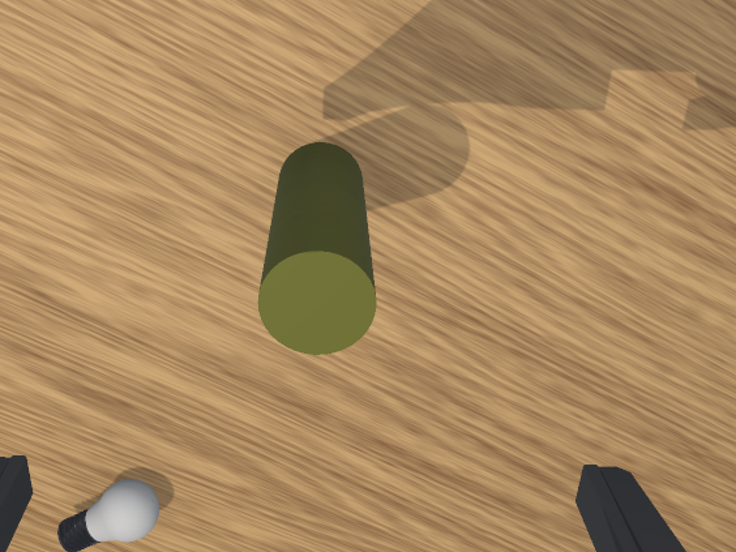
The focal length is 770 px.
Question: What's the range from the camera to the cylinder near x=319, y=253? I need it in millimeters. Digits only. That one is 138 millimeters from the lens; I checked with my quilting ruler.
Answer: 138

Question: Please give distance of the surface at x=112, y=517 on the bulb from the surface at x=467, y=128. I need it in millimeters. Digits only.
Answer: 152

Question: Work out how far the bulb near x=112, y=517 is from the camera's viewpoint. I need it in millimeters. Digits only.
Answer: 228

